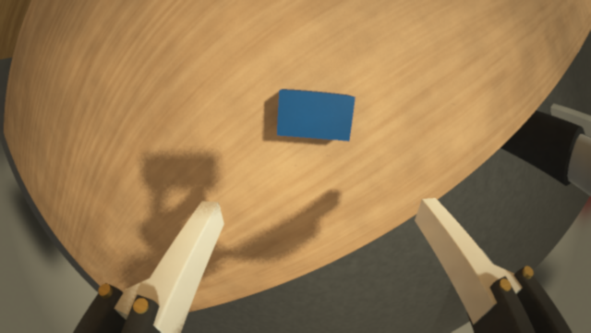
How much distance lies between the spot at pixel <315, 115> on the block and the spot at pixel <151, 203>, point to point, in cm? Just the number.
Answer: 15.8
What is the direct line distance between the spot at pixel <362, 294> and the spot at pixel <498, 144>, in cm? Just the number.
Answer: 178.5
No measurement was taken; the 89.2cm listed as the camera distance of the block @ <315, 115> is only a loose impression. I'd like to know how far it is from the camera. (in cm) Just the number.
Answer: 11
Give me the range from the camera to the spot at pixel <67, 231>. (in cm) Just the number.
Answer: 19.8
